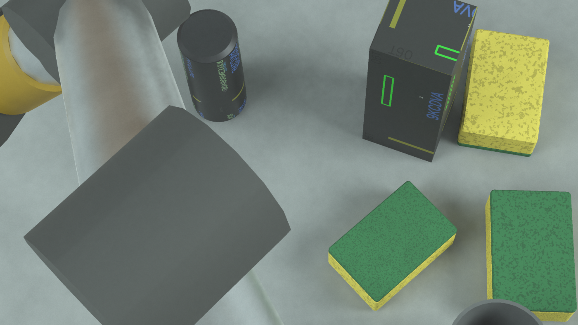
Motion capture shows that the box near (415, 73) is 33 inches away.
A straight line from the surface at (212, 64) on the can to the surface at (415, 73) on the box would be 6 inches long.
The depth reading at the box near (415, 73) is 33 inches.
